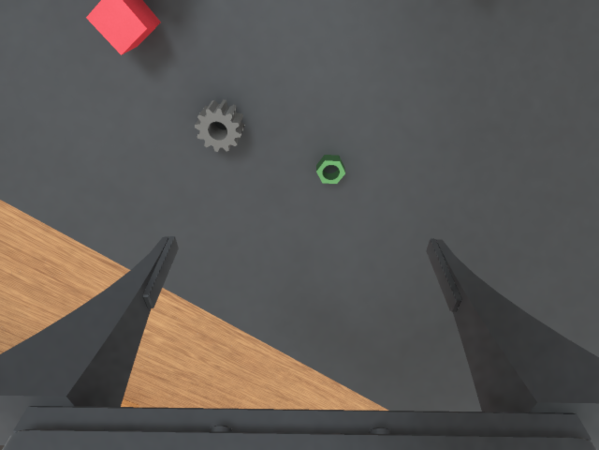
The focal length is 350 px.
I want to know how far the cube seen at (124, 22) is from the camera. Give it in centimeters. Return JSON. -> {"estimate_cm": 19.6}
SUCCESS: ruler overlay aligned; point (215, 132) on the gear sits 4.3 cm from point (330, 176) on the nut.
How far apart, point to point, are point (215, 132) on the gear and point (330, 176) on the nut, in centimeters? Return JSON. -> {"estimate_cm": 4.3}
